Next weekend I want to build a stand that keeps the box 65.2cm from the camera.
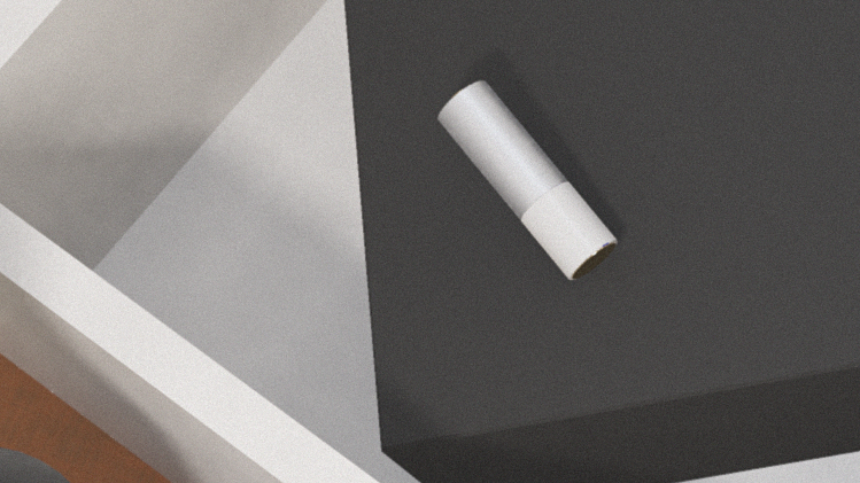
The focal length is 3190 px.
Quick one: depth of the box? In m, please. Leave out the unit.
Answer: 0.744
